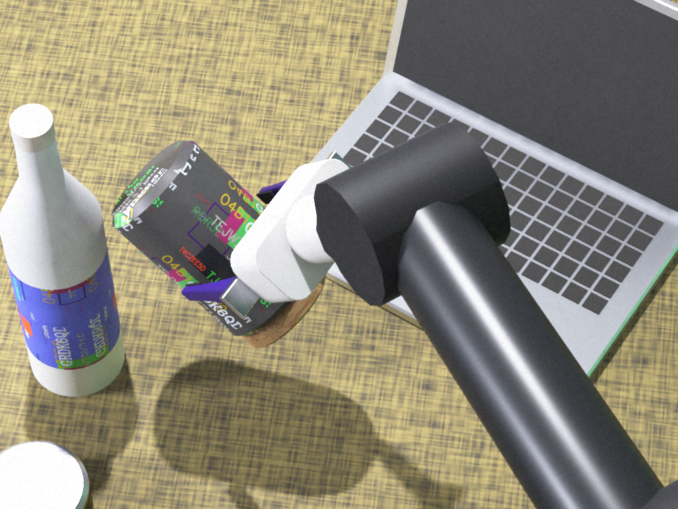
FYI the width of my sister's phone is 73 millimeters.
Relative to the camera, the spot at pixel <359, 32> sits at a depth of 1896 millimeters.
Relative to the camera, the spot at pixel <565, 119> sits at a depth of 1765 millimeters.
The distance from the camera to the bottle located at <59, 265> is 1527 millimeters.
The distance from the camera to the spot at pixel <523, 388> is 1138 millimeters.
